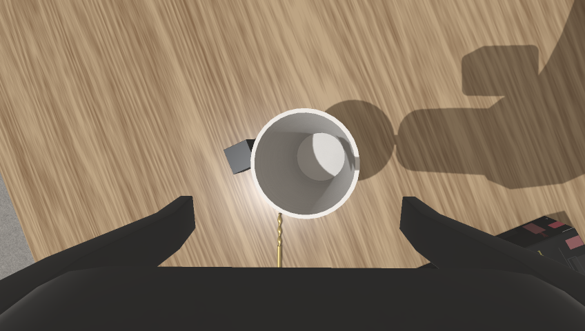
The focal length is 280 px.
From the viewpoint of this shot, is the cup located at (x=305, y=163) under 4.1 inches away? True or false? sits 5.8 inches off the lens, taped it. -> False.
